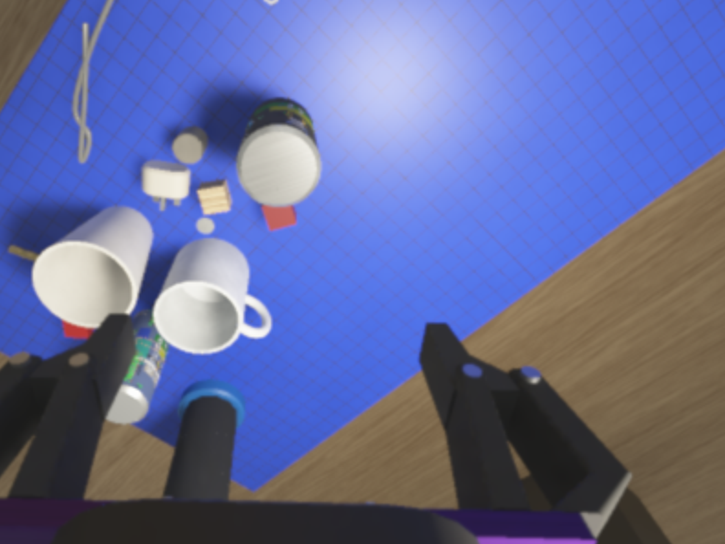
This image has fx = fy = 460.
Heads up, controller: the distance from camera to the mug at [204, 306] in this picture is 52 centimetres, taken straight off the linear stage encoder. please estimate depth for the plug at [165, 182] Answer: 42.1 centimetres
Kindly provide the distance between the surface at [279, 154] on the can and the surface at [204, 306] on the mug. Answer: 25.5 centimetres
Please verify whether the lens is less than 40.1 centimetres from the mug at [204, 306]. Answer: nope
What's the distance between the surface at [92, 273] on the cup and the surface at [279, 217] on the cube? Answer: 20.4 centimetres
